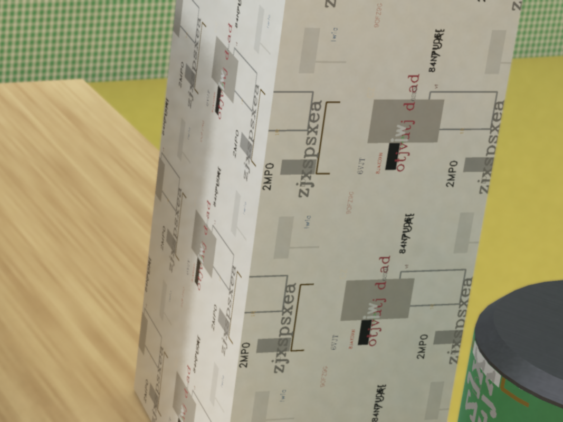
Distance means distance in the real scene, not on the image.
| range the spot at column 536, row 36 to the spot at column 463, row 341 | 1241 millimeters |
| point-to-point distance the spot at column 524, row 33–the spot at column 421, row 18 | 3227 millimeters |
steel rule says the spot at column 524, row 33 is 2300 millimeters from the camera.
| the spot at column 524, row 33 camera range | 2300 millimeters |
